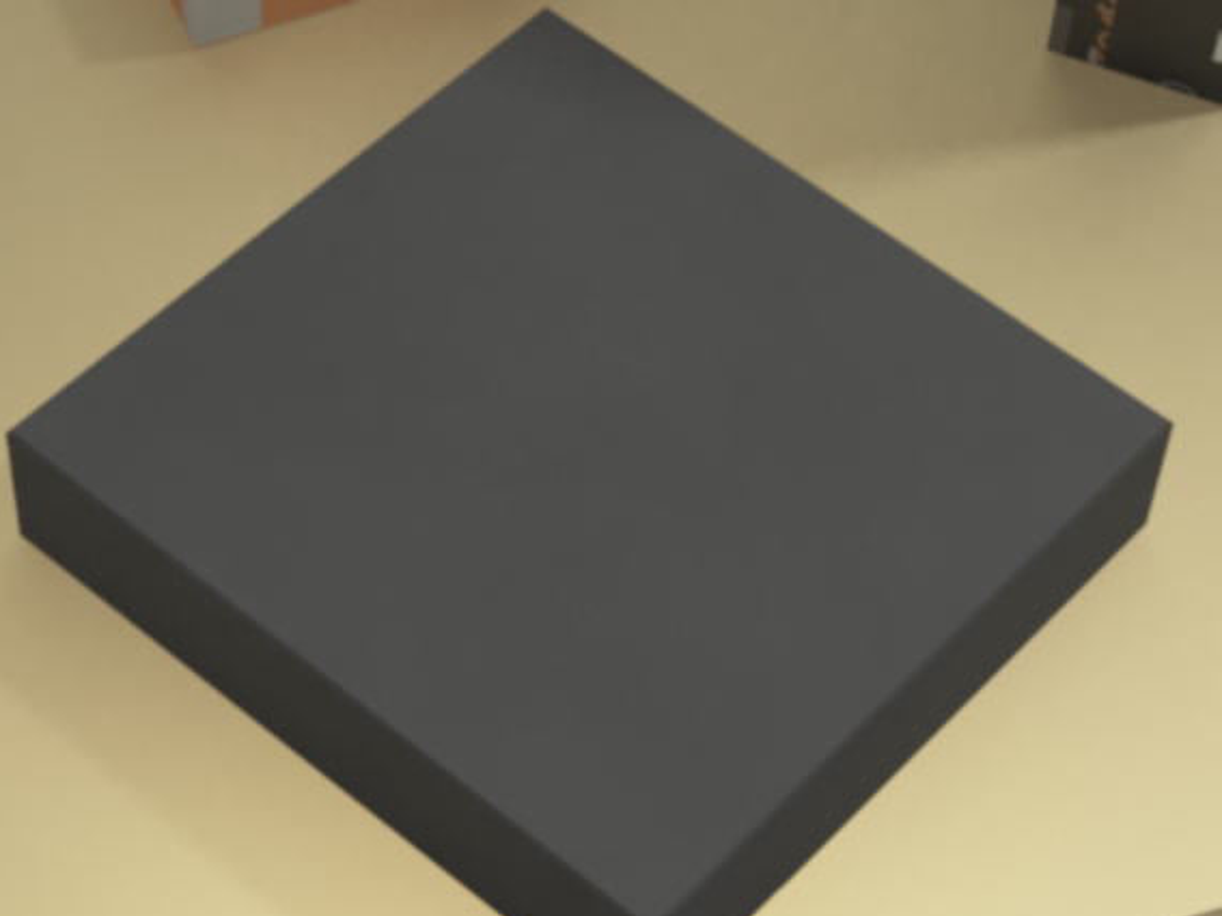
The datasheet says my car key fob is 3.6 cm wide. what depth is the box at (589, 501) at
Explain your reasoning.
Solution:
Physical size ≈ 15.8 cm
Opposite edges: (272, 222), (927, 741)
Size in the image = sqrt((927 - 272)^2 + (741 - 222)^2) = 836 px
Focal length ≈ 3700 px
Distance from the camera = focal length * physical size / size in the image = 3700 * 15.8 / 836 = 69.9 cm
